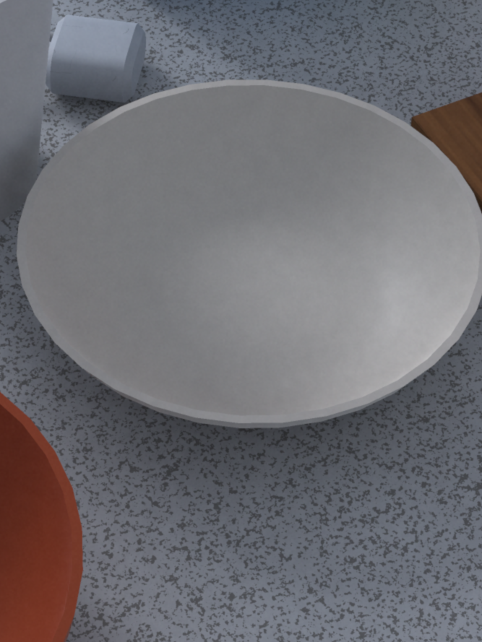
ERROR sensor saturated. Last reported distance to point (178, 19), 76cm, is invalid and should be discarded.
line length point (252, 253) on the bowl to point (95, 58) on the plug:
10.3cm
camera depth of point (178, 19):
79.9cm
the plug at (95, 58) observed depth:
75.3cm
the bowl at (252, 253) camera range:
71.1cm
